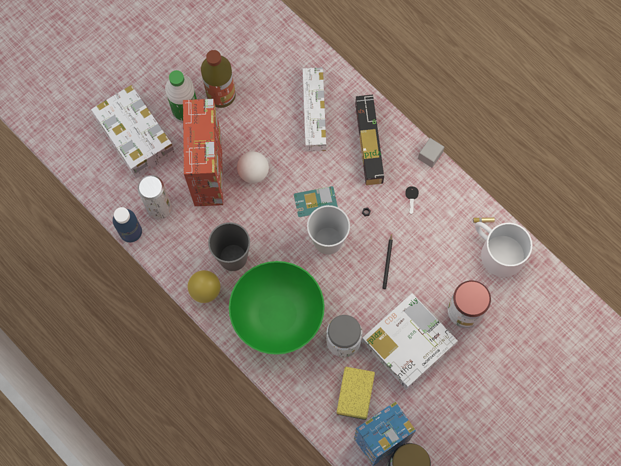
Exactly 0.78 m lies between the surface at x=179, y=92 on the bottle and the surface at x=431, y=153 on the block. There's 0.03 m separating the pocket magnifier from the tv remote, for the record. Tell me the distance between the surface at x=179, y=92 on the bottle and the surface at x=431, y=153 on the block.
0.78 m
